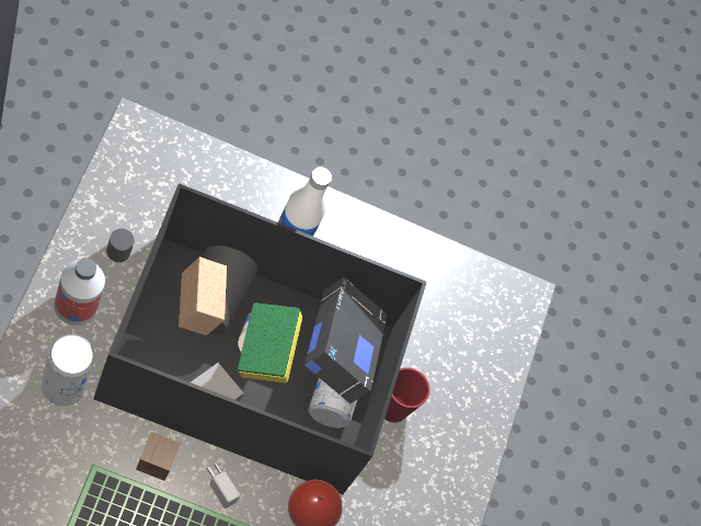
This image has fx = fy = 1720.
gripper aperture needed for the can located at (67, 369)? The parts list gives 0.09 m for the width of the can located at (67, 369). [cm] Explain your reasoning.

Actual size = 9.0 cm (your figure)
Answer: 9.0 cm
